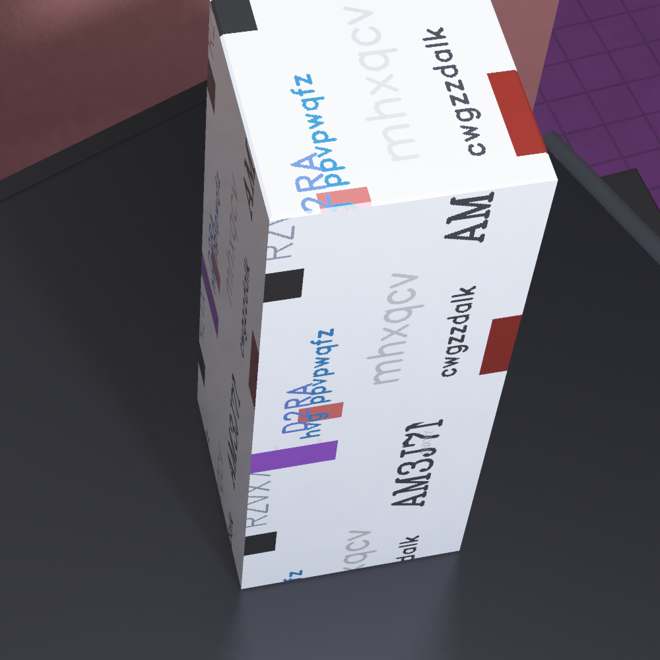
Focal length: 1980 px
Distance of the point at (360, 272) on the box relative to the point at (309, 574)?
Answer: Roughly 16.1 cm
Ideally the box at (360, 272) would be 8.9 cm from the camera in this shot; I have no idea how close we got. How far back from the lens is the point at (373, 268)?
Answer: Roughly 49.1 cm
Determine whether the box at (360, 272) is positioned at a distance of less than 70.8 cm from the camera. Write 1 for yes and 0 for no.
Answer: 1
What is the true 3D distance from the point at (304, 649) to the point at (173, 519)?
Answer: Roughly 6.1 cm
